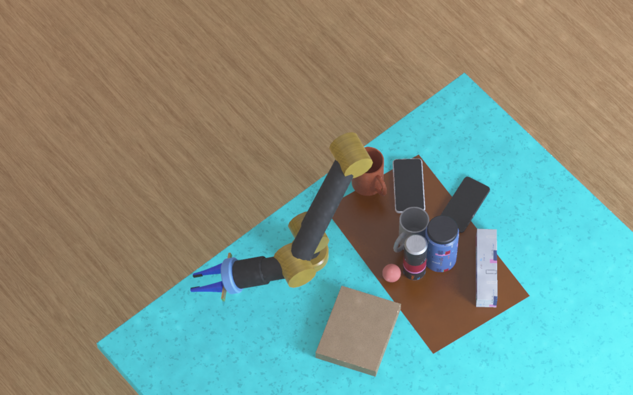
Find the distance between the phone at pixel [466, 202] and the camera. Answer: 500 centimeters.
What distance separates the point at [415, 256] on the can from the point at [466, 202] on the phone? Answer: 27 centimeters.
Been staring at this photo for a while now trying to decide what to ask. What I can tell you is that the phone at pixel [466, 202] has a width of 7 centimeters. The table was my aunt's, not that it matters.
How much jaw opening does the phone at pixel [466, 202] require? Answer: 7 centimeters.
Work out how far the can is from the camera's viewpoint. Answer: 497 centimeters.
